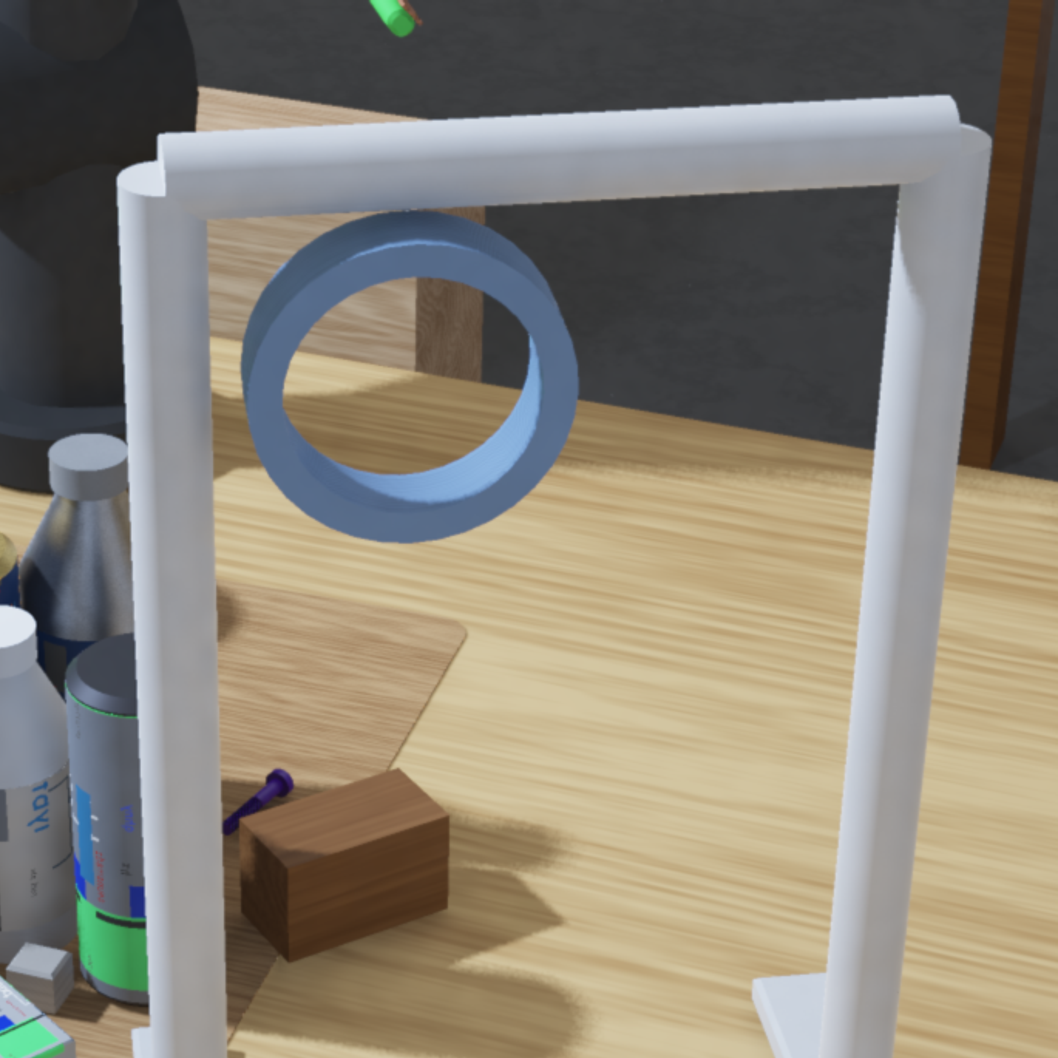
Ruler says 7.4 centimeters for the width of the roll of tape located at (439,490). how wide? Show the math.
True size ~ 7.4 cm (your figure)
No estimate is needed, so the answer is 7.4 cm.
